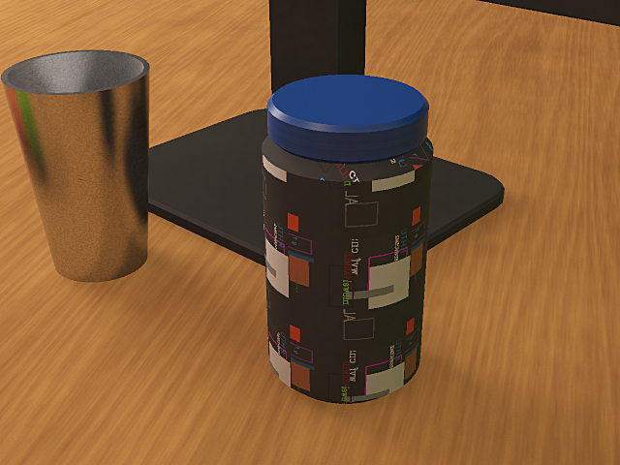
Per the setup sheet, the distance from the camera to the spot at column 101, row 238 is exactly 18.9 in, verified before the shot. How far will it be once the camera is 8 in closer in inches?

10.9 in

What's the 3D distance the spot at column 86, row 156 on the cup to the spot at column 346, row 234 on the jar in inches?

6.6 in

